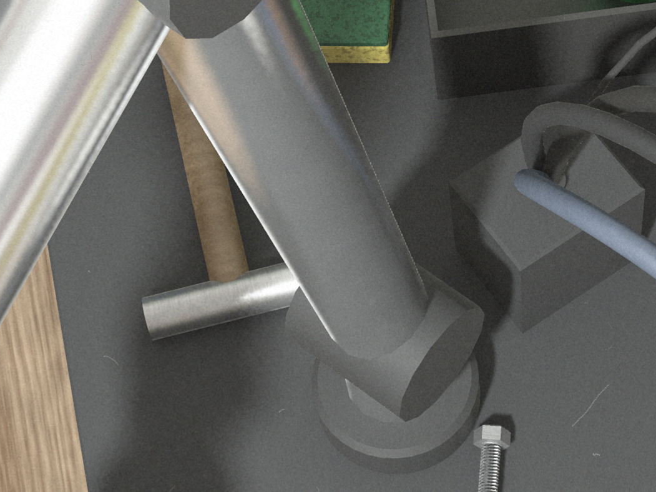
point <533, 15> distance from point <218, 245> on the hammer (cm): 26
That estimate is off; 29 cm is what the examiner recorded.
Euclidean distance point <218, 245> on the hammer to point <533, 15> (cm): 29
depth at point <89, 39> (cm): 72
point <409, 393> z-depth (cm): 120
